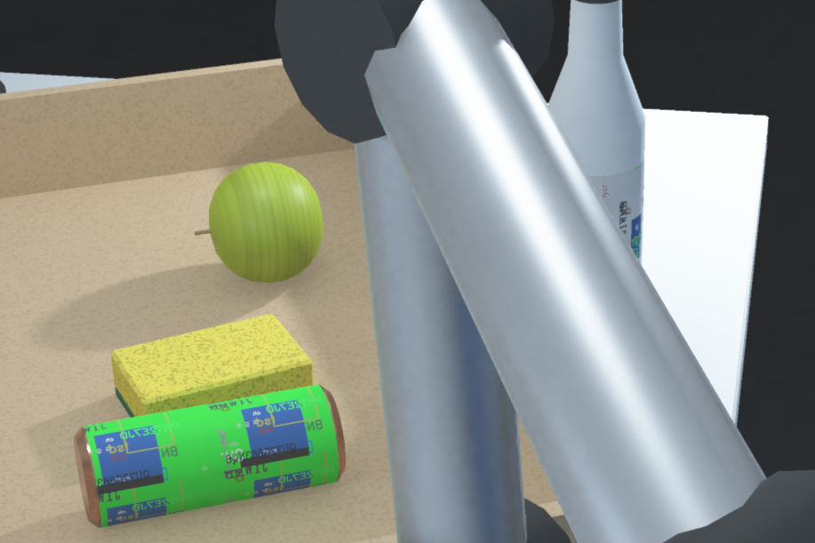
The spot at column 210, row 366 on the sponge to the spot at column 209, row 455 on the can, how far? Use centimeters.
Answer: 11.1 centimetres
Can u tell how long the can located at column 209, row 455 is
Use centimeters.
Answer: 13.6 centimetres
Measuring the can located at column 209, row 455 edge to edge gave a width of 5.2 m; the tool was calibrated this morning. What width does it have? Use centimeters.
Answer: About 5.2 centimetres, going by the photo. Is 5.2 m a typo?
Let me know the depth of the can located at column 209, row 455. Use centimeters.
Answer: 102.5 centimetres
